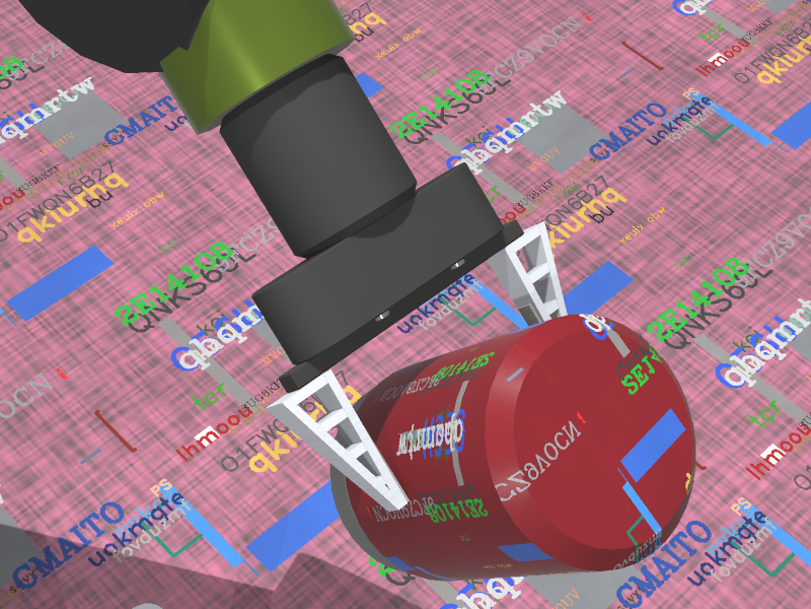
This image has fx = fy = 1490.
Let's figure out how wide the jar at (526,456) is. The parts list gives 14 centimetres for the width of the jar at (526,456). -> 14 centimetres.
